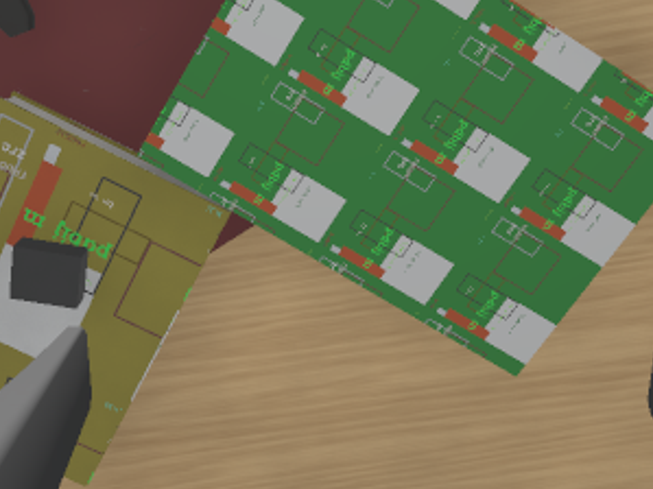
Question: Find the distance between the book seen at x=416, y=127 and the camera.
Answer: Roughly 14.4 inches

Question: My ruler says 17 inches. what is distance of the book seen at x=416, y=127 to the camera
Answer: 17 inches

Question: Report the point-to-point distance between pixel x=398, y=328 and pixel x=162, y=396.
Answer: Roughly 6.1 inches

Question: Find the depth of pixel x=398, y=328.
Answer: Roughly 20.4 inches

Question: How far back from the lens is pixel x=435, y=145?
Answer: Roughly 17.1 inches

